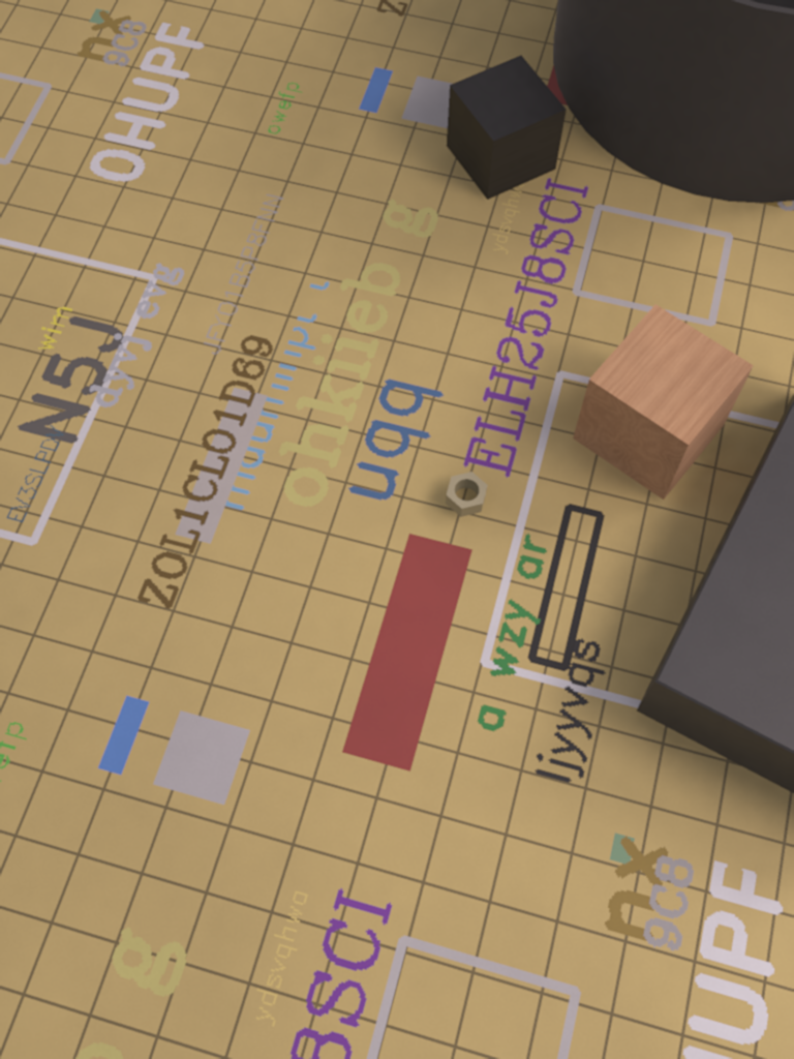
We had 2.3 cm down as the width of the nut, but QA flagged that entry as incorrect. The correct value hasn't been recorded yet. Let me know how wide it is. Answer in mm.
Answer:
16 millimeters
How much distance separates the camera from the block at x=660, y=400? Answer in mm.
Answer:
481 millimeters
